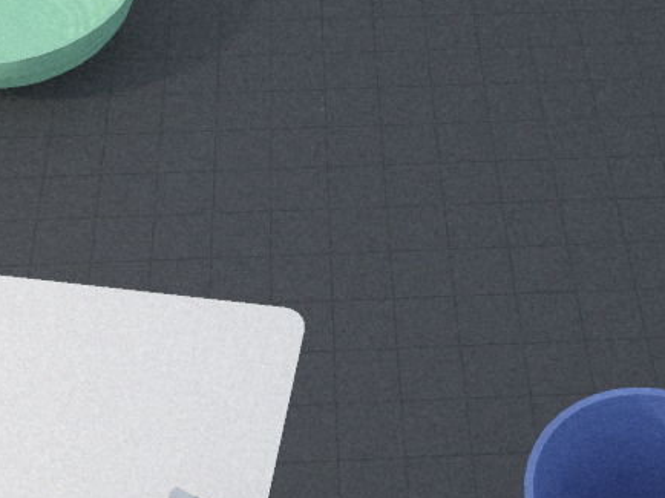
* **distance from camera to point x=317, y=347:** 62cm
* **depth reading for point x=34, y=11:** 77cm
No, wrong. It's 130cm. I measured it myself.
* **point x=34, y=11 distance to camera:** 130cm
